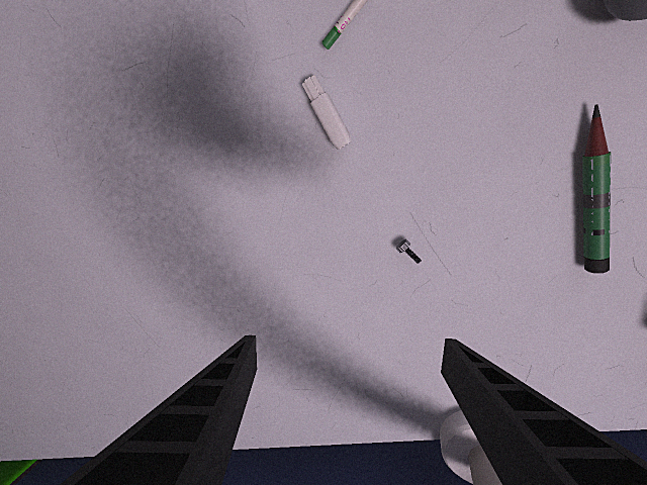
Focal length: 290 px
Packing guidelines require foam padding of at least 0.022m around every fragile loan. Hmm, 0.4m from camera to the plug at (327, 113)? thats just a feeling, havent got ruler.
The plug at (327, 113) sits 0.223m from the camera.
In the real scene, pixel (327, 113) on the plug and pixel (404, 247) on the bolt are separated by 0.122m, point to point.
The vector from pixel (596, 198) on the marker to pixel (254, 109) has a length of 0.261m.
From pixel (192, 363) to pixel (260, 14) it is 0.388m.
